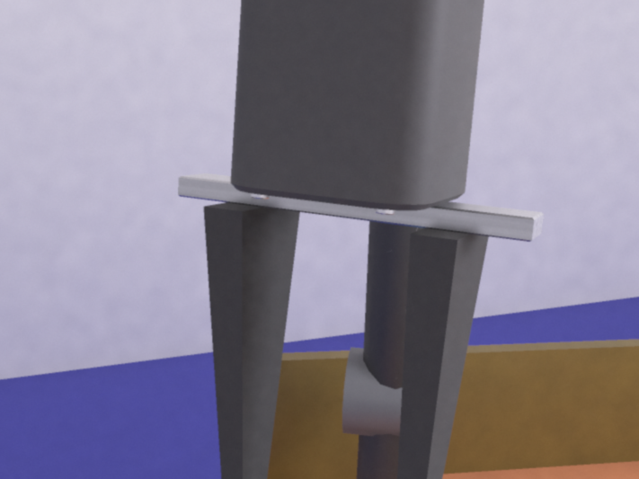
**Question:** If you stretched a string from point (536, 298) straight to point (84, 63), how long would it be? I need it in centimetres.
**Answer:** 219.6

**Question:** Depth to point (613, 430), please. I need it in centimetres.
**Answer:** 103.9

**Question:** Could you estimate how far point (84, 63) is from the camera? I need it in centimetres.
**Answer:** 283.3

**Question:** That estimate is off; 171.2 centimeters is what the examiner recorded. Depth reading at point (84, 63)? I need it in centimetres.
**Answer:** 171.2

